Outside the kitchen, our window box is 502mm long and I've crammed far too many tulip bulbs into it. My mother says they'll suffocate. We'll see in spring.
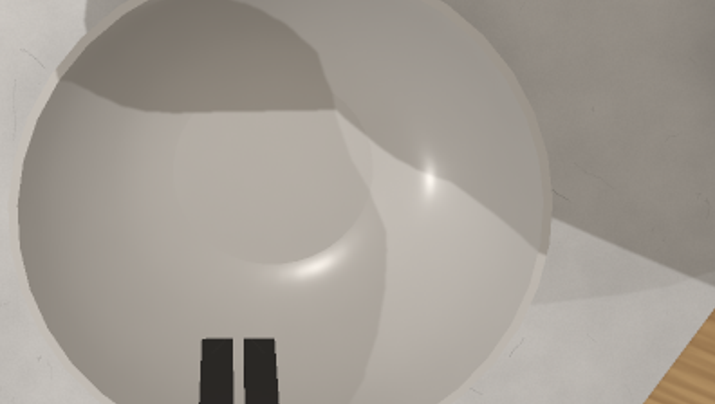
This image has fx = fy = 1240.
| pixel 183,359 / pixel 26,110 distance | 106mm. |
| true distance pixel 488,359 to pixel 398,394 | 36mm. |
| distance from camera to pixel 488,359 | 426mm. |
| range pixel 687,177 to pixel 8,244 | 252mm. |
